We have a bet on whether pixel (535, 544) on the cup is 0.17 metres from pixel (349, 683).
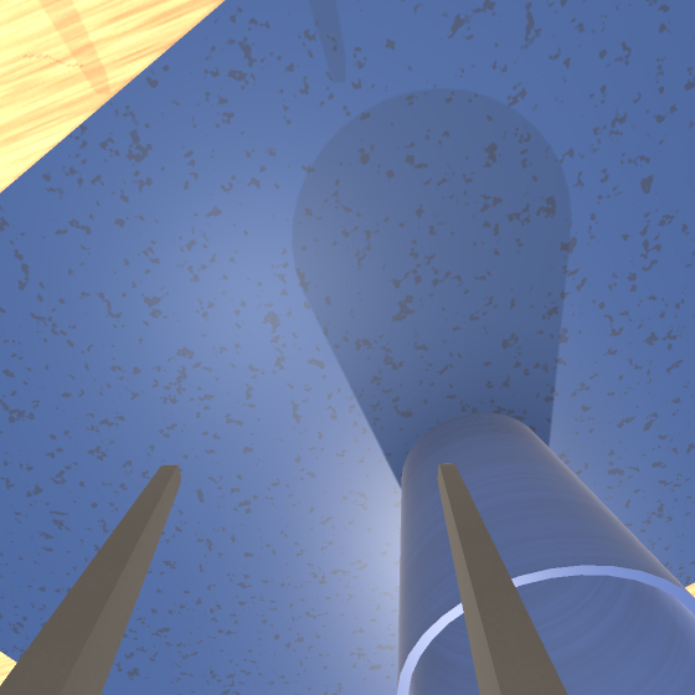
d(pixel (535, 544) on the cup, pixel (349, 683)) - 0.19 metres.
